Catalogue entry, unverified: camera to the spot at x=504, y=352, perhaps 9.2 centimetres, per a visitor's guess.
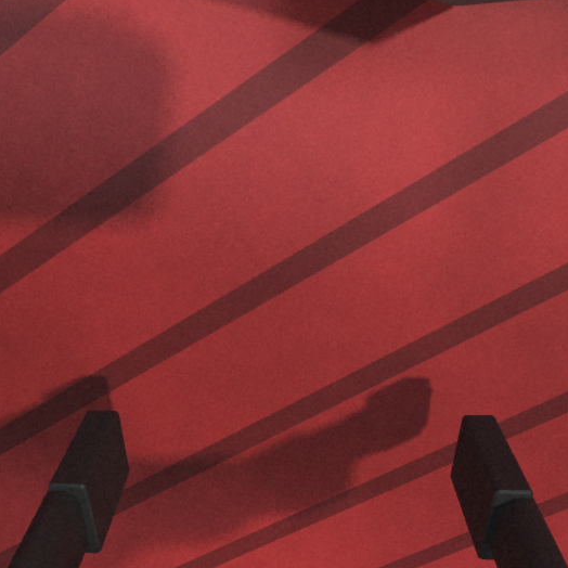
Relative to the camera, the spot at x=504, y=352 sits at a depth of 14.6 centimetres.
